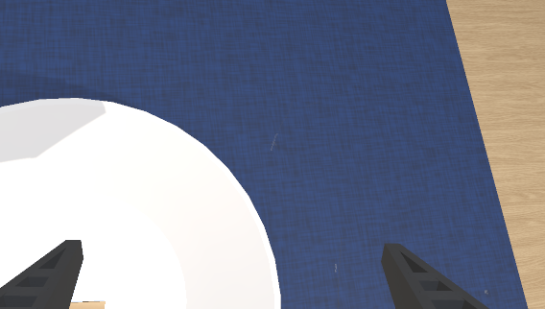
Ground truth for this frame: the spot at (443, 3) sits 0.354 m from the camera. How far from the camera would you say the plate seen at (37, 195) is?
roughly 0.23 m
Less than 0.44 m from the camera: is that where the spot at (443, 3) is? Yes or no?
yes
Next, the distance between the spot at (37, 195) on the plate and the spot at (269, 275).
roughly 0.116 m
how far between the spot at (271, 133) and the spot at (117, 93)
roughly 0.088 m
